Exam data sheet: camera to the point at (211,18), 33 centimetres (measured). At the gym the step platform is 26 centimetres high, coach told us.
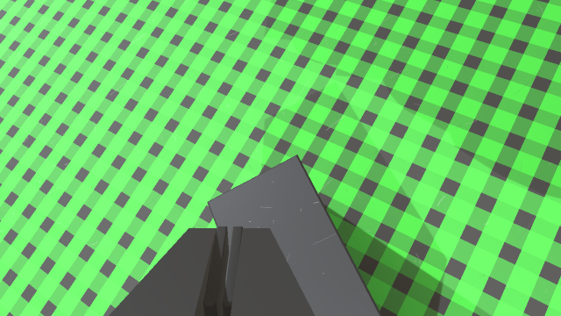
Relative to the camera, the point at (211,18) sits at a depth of 33 centimetres.
